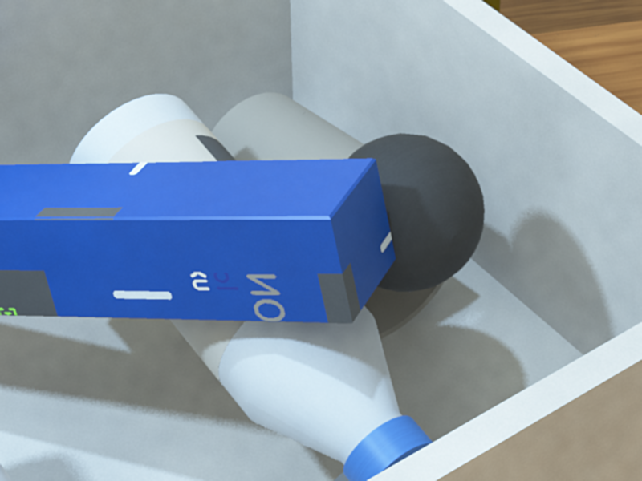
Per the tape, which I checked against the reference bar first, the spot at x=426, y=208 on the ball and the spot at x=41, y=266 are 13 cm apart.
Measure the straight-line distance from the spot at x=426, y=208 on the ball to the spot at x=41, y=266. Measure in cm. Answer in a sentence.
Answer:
The Euclidean distance from the spot at x=426, y=208 on the ball to the spot at x=41, y=266 measures 13 cm.
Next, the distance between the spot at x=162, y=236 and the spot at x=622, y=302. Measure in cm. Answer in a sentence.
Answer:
The distance from the spot at x=162, y=236 to the spot at x=622, y=302 is 18 cm.
